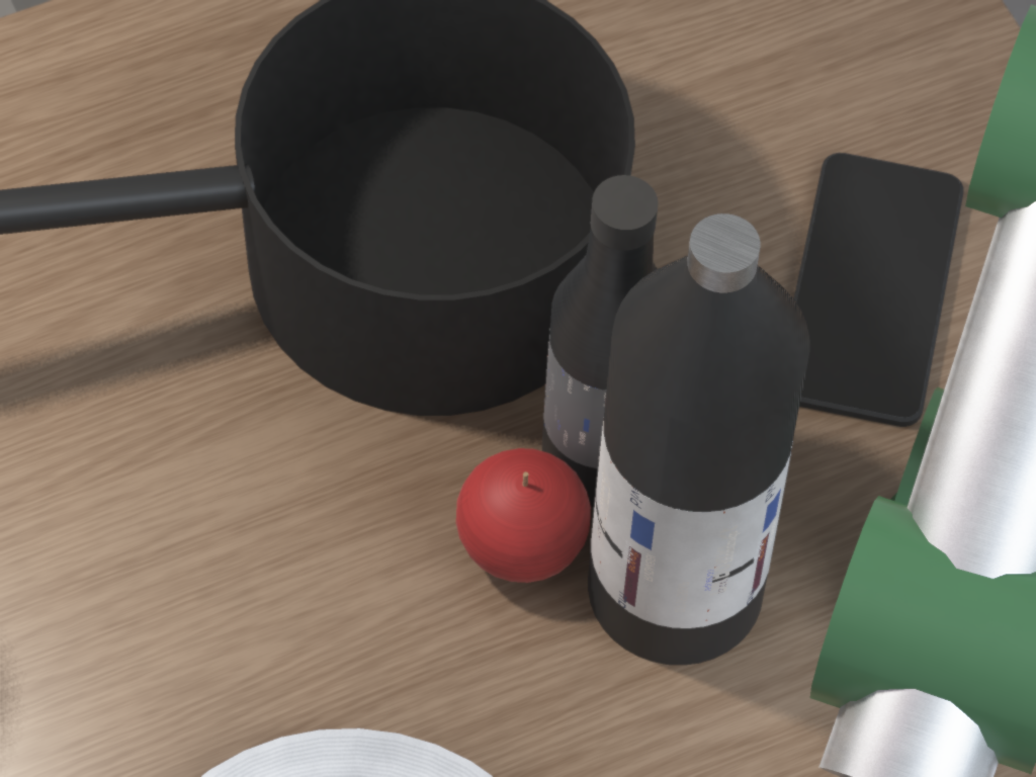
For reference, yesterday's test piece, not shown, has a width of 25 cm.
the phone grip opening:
8 cm.
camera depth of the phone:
188 cm.
